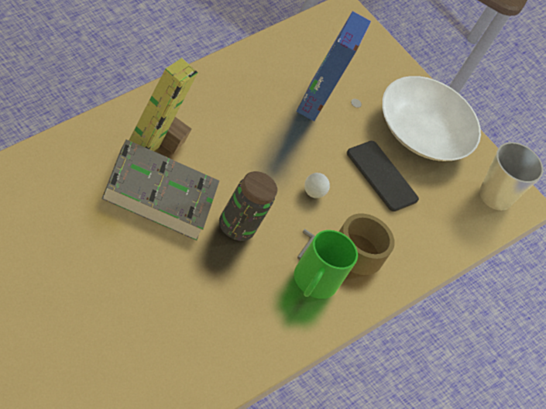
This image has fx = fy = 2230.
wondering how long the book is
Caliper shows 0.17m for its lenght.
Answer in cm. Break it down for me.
Actual span = 17.0 cm (your figure)
Answer: 17.0 cm
